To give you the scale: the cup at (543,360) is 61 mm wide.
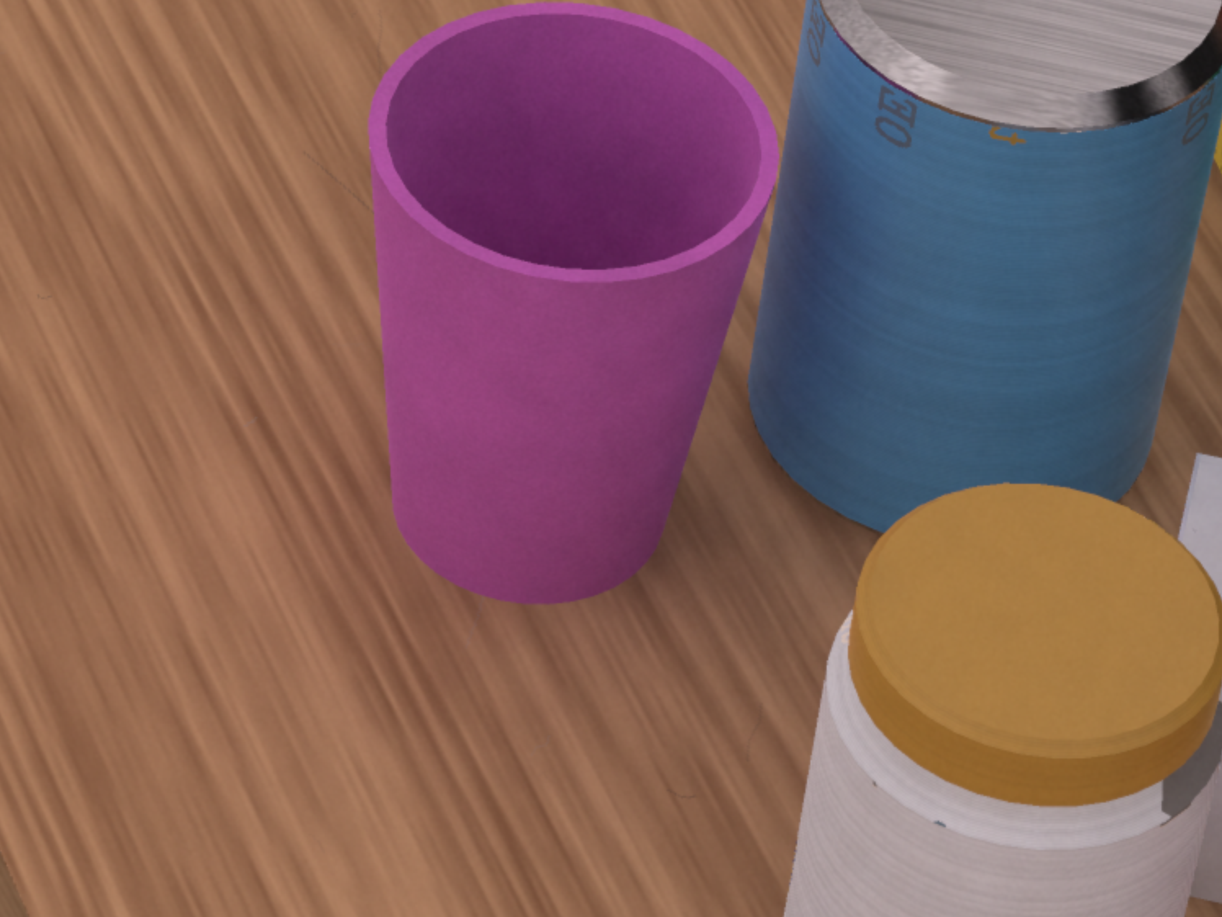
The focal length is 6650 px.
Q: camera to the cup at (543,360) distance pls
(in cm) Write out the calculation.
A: Actual span ≈ 6.1 cm (as stated)
Endpoints: (381, 313), (738, 290)
Span in pixels = √((738 − 381)² + (313 − 290)²) = 358 px
Depth = focal length × actual span / span in pixels = 6650 × 6.1 / 358 = 113.3 cm
